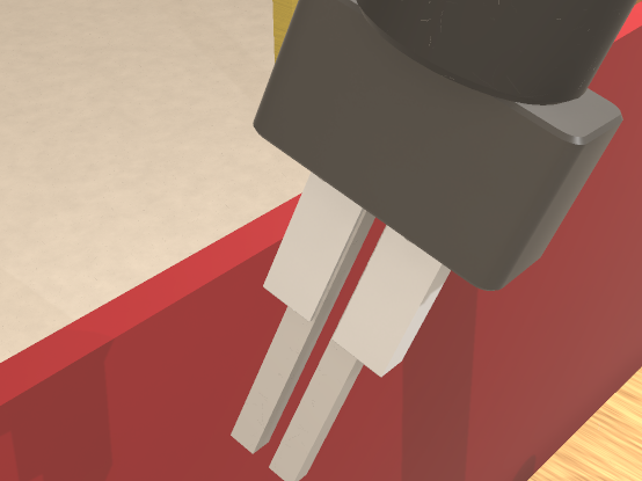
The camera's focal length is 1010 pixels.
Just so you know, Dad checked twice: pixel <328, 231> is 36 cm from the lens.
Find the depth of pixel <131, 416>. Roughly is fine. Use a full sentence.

The camera sees pixel <131, 416> at a depth of 45 cm.

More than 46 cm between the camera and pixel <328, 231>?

No

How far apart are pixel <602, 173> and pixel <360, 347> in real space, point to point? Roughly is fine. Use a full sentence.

The distance from pixel <602, 173> to pixel <360, 347> is 42 cm.

